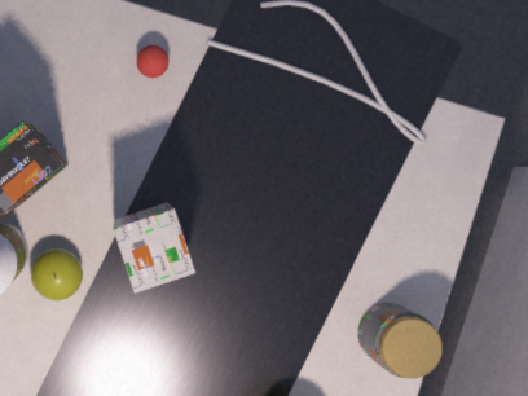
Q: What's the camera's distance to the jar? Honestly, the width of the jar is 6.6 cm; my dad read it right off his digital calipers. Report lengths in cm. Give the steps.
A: Real size = 6.6 cm (from the question)
Opposite edges: (380, 366), (418, 315)
Size in pixels = √((418 - 380)² + (366 - 315)²) = 64 px
Focal length ≈ 1080 px
Depth = focal length · real size / size in pixels = 1080 · 6.6 / 64 = 111.4 cm
